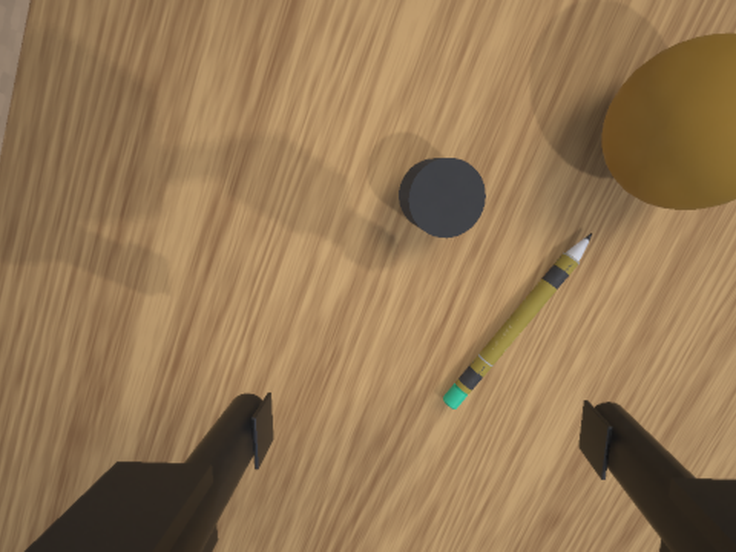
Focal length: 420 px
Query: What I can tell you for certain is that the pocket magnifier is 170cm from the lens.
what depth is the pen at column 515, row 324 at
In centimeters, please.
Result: 20.8cm
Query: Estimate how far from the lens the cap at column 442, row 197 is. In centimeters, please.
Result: 17.2cm
